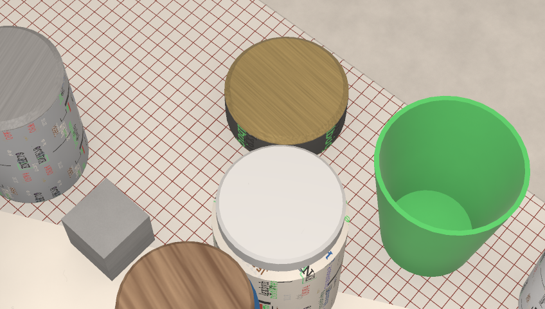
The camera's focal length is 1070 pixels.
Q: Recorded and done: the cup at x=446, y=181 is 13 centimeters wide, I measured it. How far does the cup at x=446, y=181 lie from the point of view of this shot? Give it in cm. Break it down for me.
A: Real size ≈ 13.0 cm (given)
Opposite edges: (381, 237), (501, 115)
Size in the image = √((501 - 381)² + (237 - 115)²) = 171 px
Distance from the camera = focal length × real size / size in the image = 1070 × 13.0 / 171 = 81.3 cm
